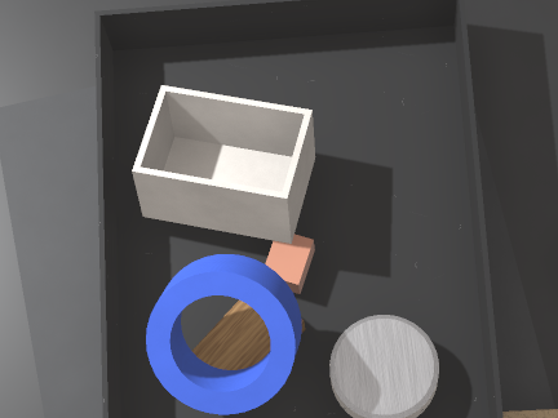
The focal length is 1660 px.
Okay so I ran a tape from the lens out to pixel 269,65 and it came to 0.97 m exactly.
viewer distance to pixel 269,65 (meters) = 0.97
